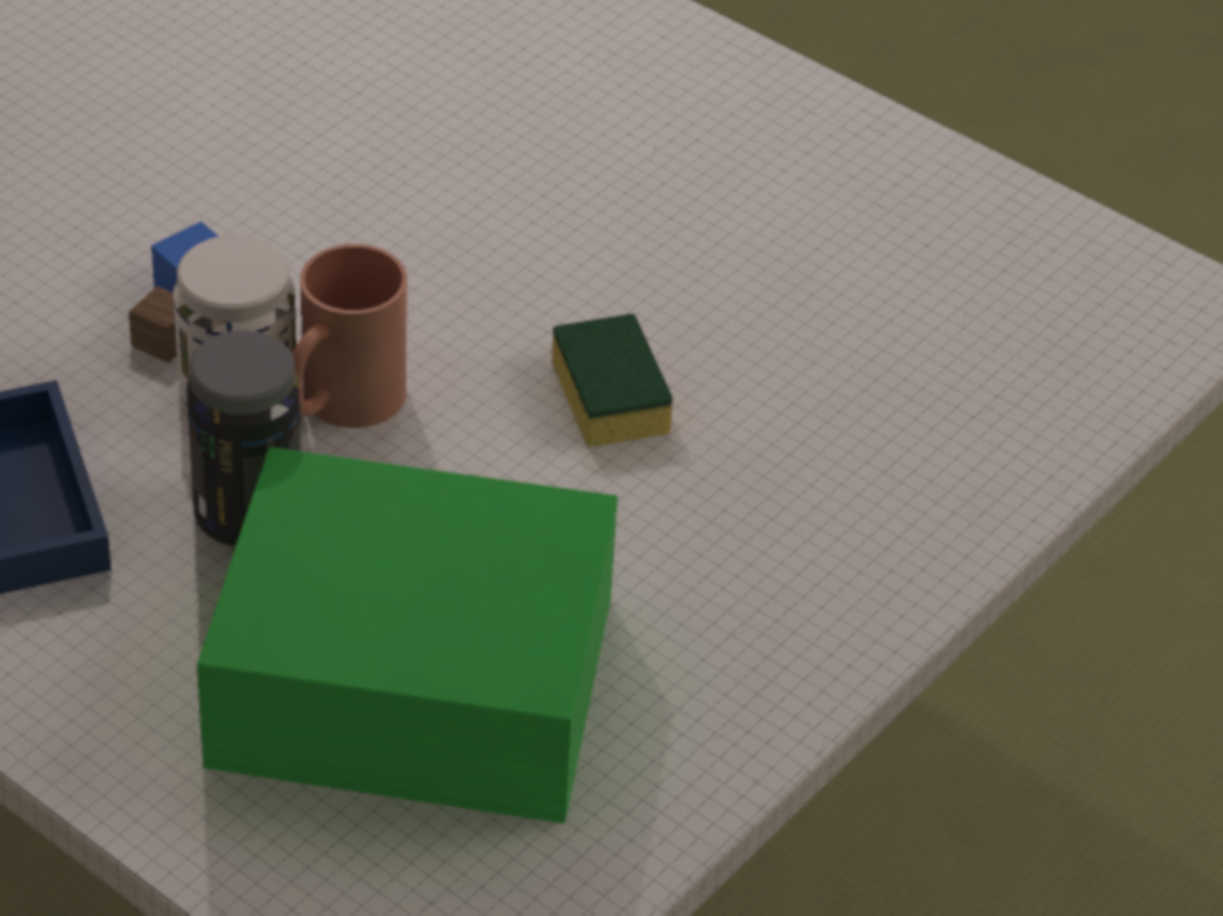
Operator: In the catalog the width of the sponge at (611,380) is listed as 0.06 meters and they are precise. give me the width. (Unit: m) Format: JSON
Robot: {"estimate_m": 0.06}
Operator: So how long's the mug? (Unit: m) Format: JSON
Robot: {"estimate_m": 0.11}
